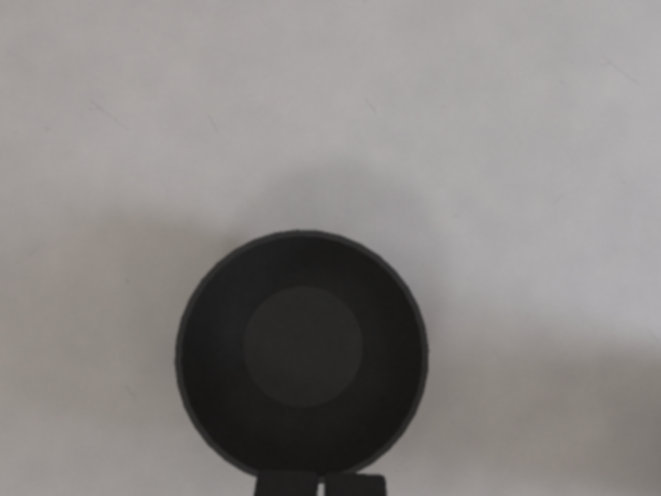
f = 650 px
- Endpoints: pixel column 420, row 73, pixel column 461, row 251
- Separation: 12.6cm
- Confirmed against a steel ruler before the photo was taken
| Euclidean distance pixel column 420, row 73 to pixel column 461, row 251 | 12.6cm. |
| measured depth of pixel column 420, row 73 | 44.8cm. |
